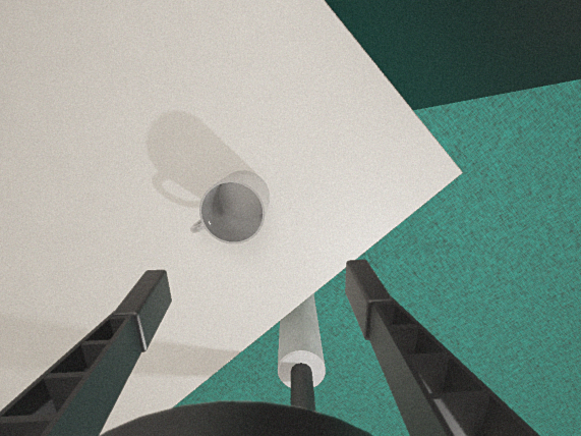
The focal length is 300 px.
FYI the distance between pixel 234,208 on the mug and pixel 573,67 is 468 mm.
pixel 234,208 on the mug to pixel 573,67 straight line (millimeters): 468
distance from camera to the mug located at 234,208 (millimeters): 419
